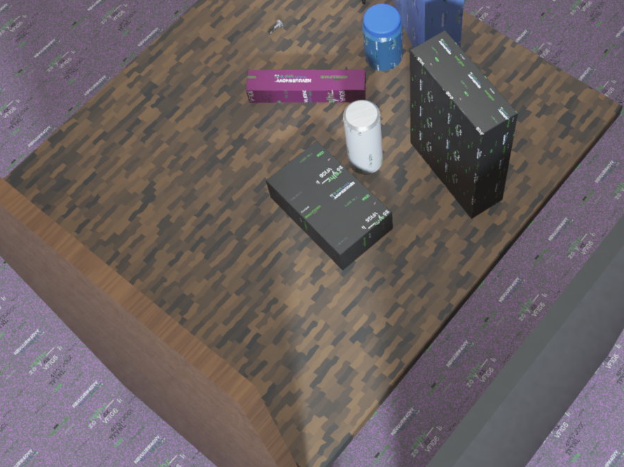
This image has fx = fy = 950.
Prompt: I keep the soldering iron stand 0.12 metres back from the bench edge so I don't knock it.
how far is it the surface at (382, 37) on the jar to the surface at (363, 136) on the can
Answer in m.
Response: 0.2 metres

